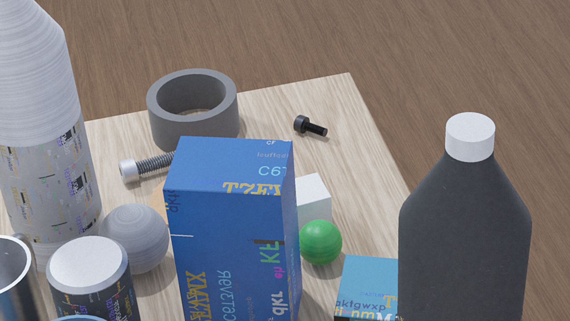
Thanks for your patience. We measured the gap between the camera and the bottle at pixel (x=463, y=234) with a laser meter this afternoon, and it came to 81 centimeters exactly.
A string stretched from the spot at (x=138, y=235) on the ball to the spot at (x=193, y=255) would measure 12.7 centimeters.
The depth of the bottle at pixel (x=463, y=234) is 81 centimeters.
